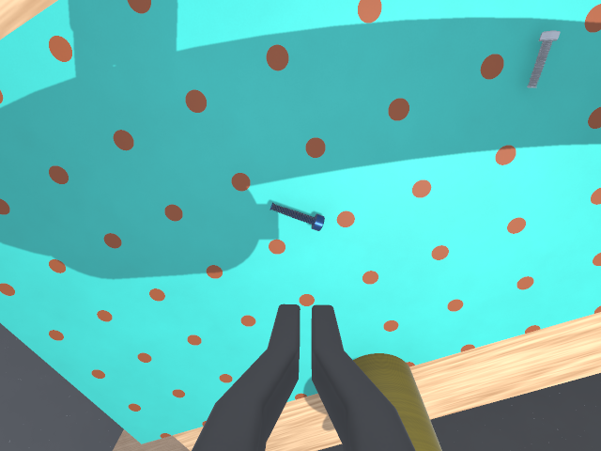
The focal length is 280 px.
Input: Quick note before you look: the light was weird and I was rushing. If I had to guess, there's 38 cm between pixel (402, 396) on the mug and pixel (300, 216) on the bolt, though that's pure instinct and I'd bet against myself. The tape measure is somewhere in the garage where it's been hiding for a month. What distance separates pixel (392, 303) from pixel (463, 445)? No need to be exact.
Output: That's roughly 41 cm.
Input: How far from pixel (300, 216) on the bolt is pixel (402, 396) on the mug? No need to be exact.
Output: Roughly 17 cm.
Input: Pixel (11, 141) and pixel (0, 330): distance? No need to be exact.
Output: Roughly 41 cm.
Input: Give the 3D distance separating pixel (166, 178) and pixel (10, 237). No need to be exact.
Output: 14 cm or so.
